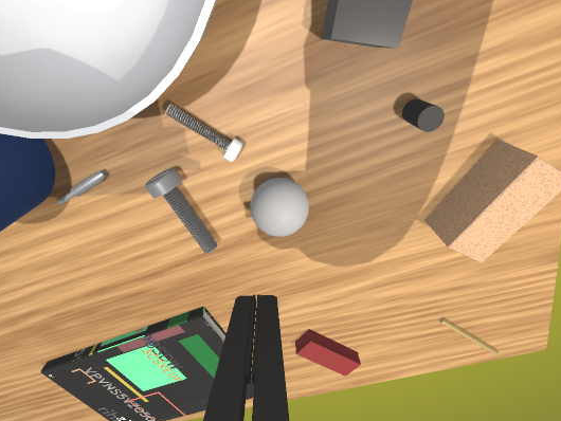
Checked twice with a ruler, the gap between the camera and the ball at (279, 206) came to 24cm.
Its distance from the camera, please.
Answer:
24cm
